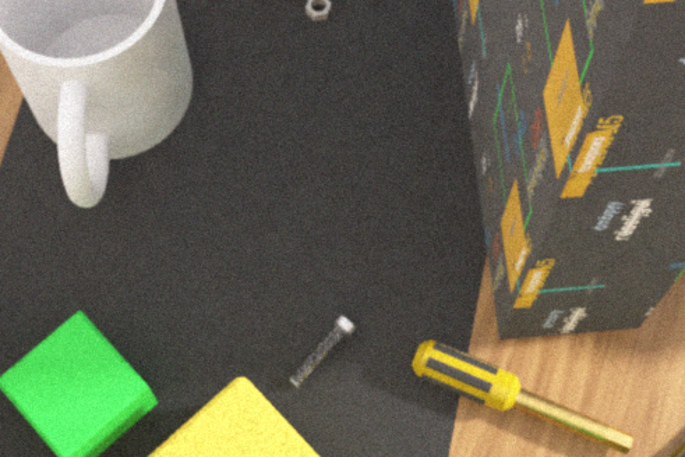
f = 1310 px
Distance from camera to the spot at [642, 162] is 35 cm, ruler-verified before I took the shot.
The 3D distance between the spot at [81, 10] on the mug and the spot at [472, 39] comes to 17 cm.
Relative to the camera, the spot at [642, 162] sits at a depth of 35 cm.
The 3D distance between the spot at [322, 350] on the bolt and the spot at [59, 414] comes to 10 cm.
